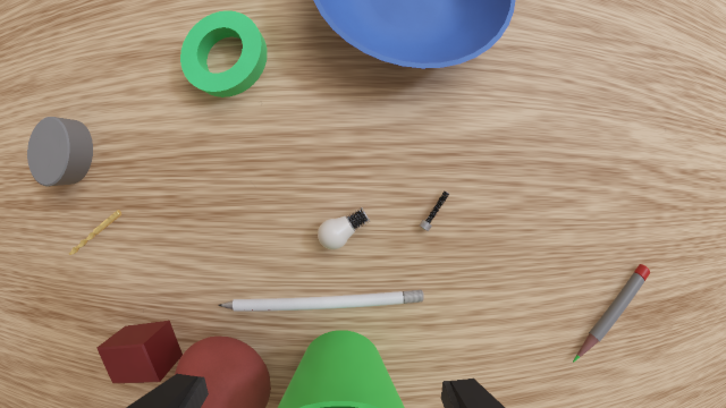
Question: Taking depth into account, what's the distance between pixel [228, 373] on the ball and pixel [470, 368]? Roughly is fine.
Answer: 7 inches.

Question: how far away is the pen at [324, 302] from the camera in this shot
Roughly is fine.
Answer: 9 inches.

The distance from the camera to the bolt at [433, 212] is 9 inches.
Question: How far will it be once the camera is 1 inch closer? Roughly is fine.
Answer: 8 inches.

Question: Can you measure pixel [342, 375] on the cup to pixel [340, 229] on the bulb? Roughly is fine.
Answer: 3 inches.

